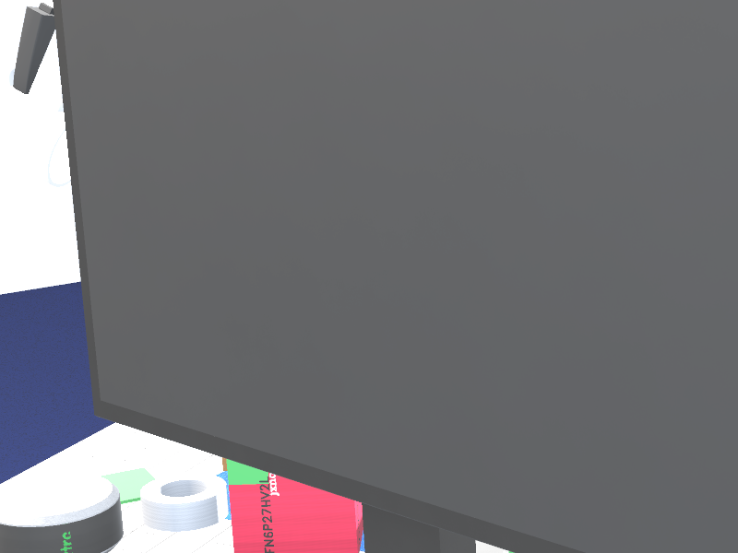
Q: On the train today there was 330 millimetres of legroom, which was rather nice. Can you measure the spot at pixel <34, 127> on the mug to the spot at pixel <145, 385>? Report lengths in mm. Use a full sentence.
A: The direct distance between the spot at pixel <34, 127> on the mug and the spot at pixel <145, 385> works out to 654 mm.
